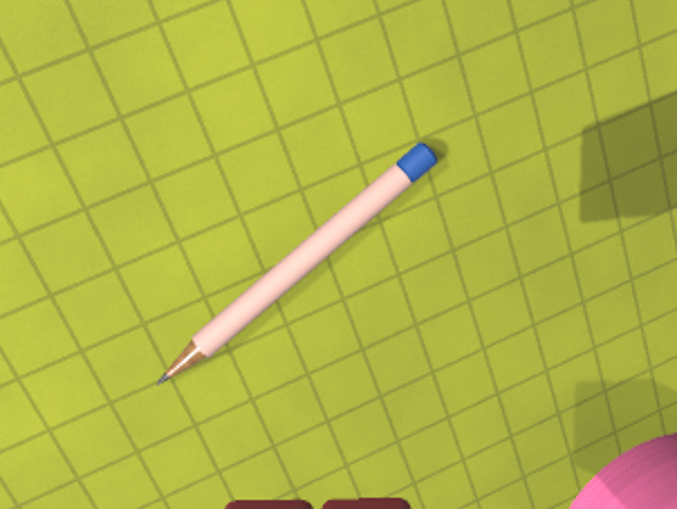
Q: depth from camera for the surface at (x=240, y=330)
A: Approximately 20.2 centimetres.
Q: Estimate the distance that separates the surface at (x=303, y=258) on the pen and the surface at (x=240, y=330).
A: Approximately 2.7 centimetres.
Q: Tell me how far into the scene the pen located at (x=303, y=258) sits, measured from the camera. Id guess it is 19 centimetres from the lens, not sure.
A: Approximately 19.8 centimetres.
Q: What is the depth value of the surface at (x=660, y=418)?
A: Approximately 26.1 centimetres.
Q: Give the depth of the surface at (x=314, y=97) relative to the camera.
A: Approximately 19.2 centimetres.
